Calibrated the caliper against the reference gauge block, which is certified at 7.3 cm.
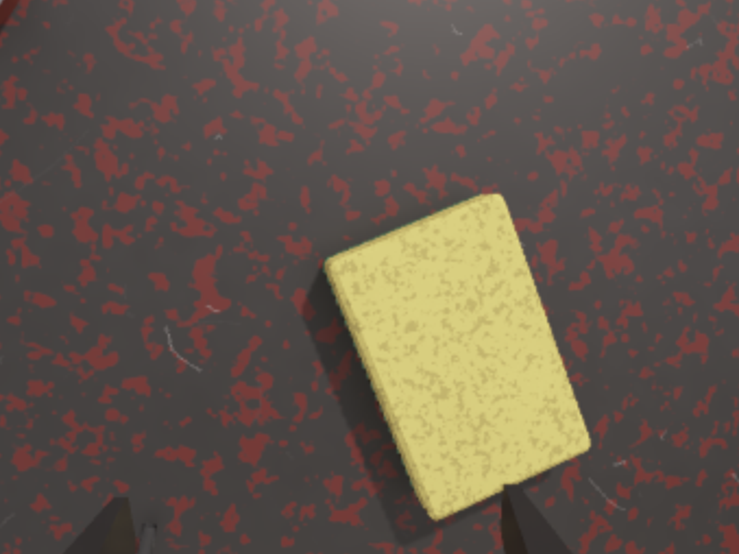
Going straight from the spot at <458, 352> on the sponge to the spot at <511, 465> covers 4.7 cm.
